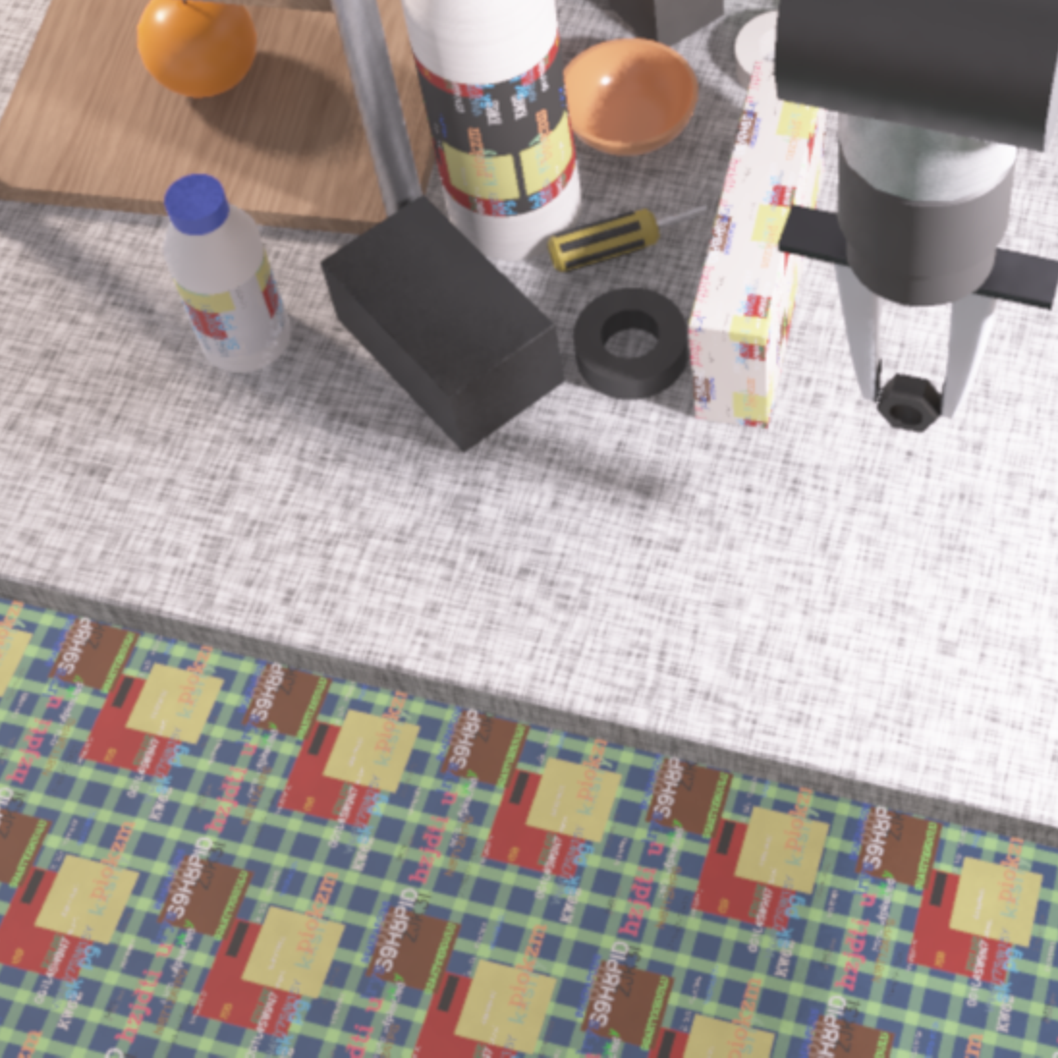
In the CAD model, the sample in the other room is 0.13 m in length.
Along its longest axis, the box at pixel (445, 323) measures 0.13 m.
